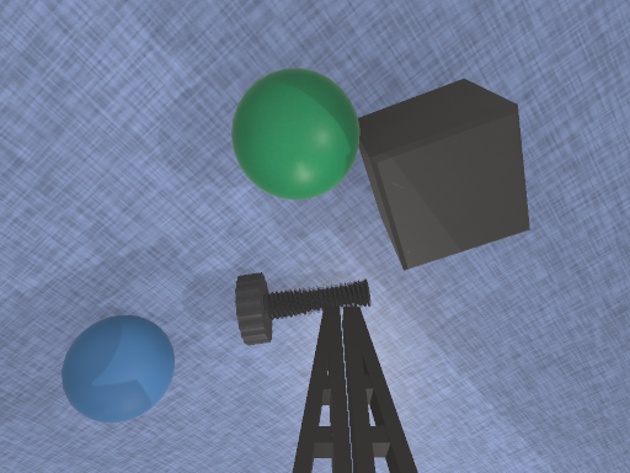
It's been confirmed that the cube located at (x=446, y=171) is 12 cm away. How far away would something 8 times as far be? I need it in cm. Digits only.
96
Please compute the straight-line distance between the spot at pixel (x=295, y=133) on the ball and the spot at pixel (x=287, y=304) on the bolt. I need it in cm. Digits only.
8.1
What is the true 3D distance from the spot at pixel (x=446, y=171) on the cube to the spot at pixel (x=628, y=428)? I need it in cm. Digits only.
26
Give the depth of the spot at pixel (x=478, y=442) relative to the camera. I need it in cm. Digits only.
26.3
